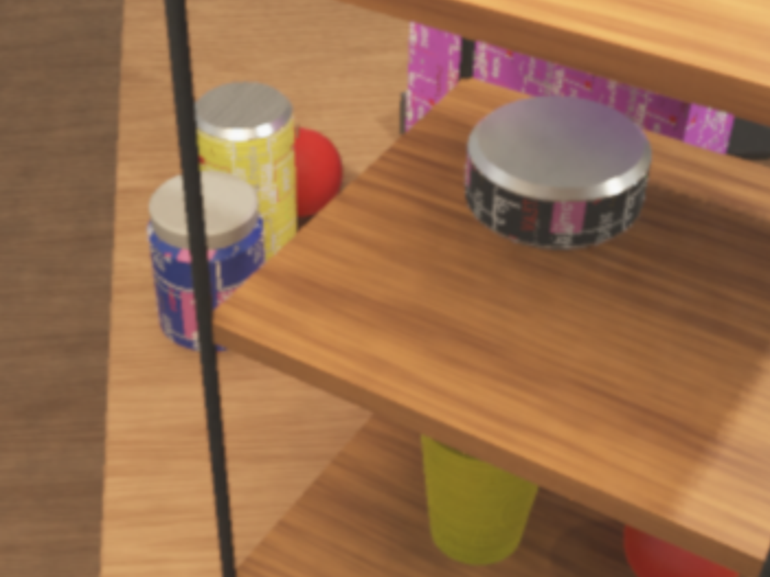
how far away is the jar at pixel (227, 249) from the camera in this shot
829mm
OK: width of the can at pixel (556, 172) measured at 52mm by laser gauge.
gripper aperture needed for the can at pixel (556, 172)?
52mm
